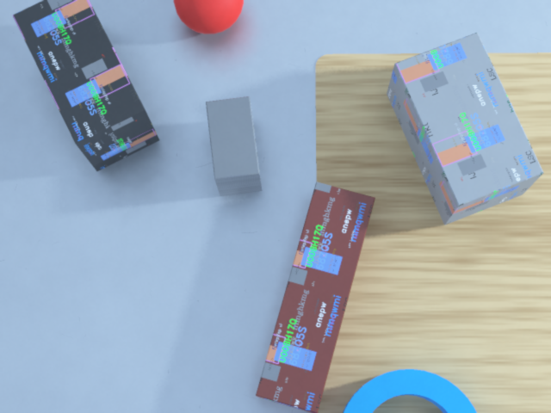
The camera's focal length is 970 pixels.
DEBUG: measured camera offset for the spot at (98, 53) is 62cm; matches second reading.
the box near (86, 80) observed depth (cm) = 62
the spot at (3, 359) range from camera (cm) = 65
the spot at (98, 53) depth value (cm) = 62
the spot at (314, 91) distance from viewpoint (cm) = 68
